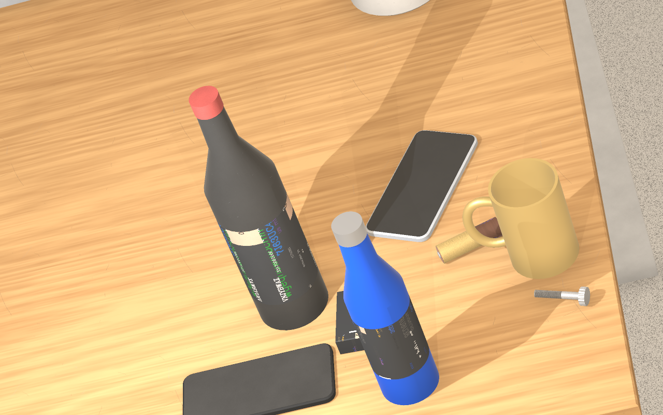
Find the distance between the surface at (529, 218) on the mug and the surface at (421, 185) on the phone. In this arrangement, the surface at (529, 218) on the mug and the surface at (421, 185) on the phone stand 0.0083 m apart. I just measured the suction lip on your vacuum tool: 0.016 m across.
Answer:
0.0083 m can't be right. It looks like about 0.22 m.
